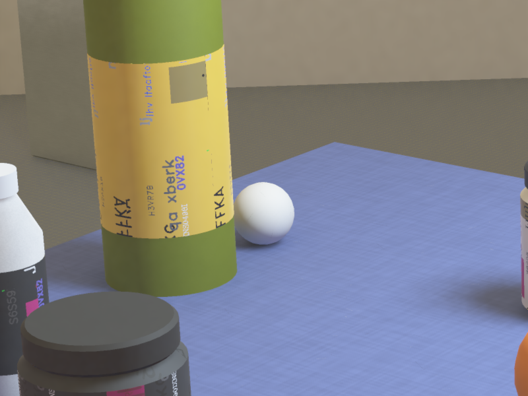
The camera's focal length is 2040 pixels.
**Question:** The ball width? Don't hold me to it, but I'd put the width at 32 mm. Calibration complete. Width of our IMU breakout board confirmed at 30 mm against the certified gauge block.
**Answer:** 41 mm

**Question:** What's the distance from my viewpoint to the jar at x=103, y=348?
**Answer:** 888 mm

